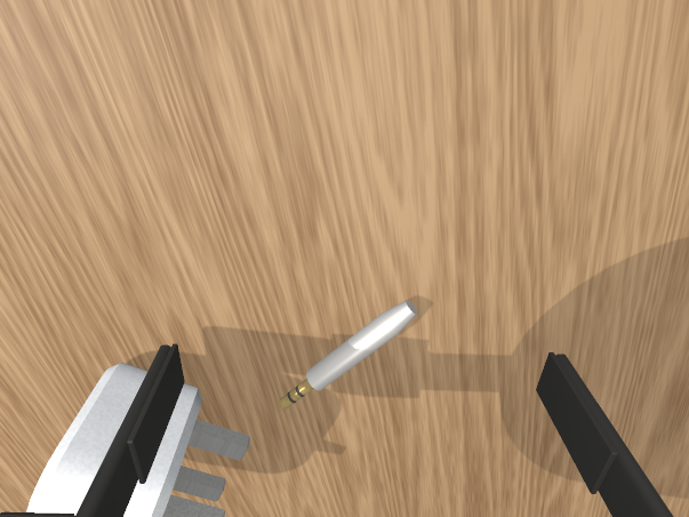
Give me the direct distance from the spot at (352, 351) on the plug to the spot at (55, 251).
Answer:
Somewhere around 7.9 cm.
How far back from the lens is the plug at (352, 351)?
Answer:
The plug at (352, 351) sits about 11.7 cm away.
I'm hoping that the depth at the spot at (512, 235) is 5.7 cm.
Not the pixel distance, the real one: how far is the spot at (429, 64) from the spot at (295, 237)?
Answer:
Roughly 4.7 cm in a straight line.
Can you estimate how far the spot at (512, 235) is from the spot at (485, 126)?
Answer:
Straight line: 2.8 cm.
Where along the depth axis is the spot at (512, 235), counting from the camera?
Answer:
Close to 10.7 cm.
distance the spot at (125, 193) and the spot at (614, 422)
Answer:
Somewhere around 15.4 cm.
